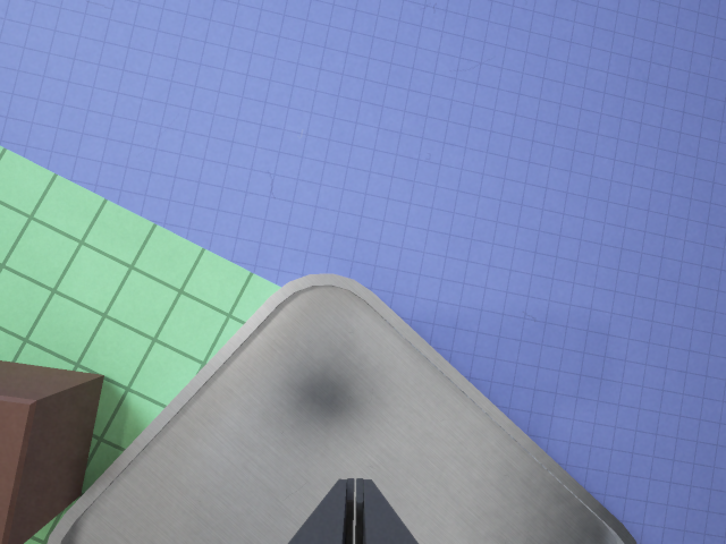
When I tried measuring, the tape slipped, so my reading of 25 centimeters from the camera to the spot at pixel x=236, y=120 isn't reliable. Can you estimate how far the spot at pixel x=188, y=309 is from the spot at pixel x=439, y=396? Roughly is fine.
12 centimeters
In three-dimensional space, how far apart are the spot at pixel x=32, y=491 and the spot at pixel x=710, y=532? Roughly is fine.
30 centimeters
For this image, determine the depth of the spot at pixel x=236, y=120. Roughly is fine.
22 centimeters
